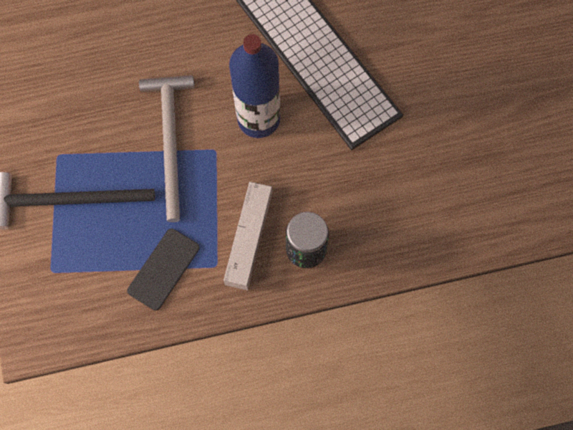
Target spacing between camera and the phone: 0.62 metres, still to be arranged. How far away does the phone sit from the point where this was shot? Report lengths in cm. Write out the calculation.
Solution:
True size ≈ 15.1 cm
Edge pixels: (141, 302), (185, 236)
Apparent size = √((185 - 141)² + (302 - 236)²) = 79 px
Focal length ≈ 820 px
Distance from the camera = focal length · true size / apparent size = 820 · 15.1 / 79 = 156.7 cm
